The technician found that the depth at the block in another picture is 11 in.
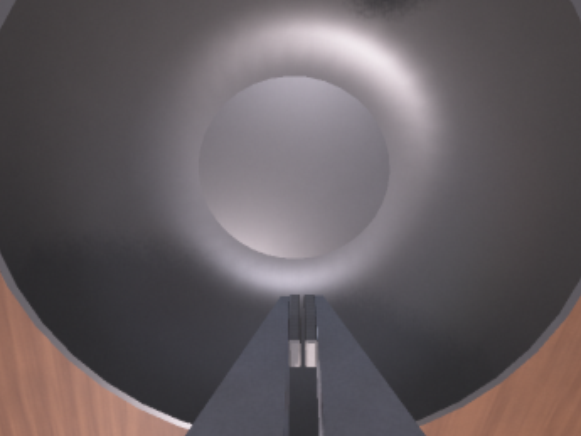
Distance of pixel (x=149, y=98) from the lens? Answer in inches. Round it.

6 in or so.

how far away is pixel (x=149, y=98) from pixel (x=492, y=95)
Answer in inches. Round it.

~4 in

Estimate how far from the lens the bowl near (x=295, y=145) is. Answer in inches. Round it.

Estimated at 7 in.

